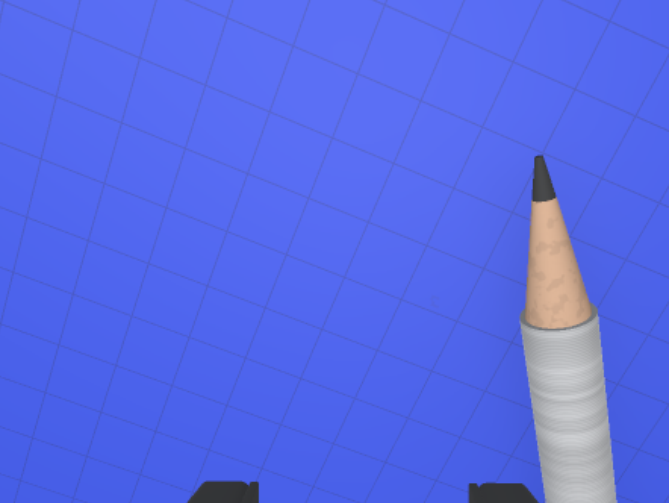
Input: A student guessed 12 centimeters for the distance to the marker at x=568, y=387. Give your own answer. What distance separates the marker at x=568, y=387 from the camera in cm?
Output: 14 centimeters.
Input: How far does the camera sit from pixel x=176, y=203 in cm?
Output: 14.9 centimeters.
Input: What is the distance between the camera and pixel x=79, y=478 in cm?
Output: 17.3 centimeters.
